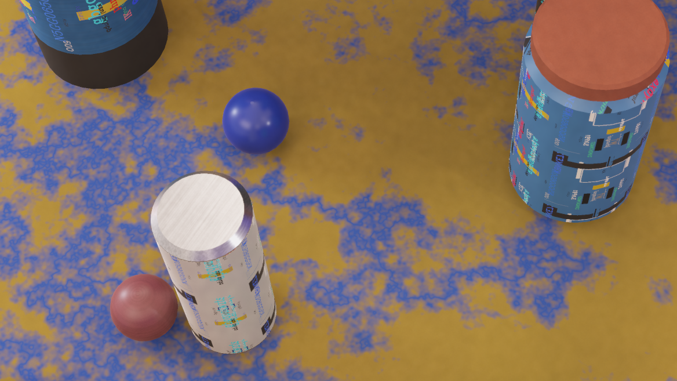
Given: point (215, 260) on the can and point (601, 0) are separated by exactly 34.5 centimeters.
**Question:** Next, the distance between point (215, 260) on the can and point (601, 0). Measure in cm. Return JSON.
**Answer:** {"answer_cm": 34.5}

